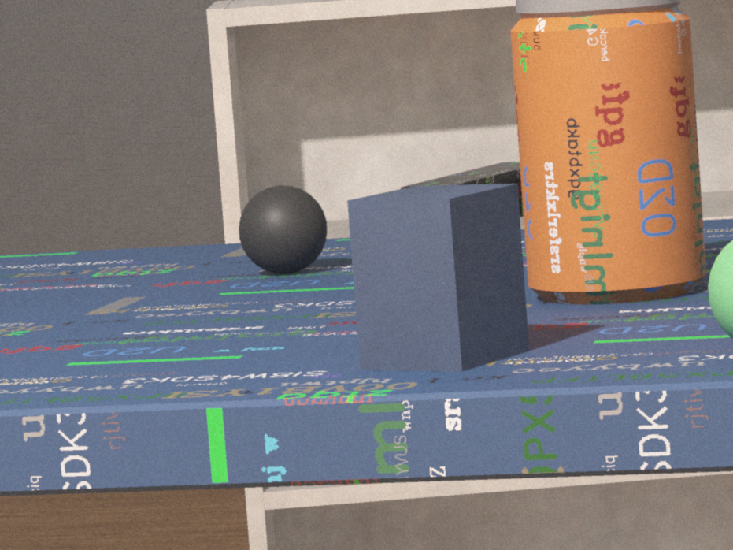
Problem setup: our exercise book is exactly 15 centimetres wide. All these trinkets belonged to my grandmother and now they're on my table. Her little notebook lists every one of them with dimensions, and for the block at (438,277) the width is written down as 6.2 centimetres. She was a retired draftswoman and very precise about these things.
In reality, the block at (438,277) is 6.2 centimetres wide.
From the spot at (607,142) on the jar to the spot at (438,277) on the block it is 16.8 centimetres.
